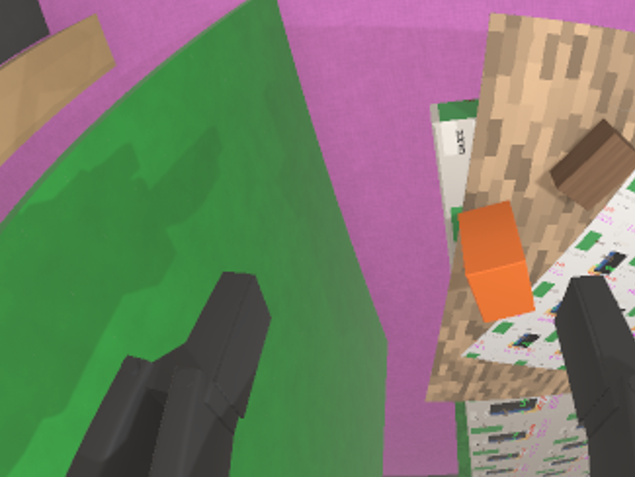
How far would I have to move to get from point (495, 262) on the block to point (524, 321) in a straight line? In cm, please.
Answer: 18 centimeters
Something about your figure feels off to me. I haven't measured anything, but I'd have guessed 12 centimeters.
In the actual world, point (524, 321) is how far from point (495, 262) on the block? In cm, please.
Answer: 18 centimeters
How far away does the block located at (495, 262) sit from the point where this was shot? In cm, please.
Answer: 24 centimeters
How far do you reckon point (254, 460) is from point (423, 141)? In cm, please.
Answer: 89 centimeters
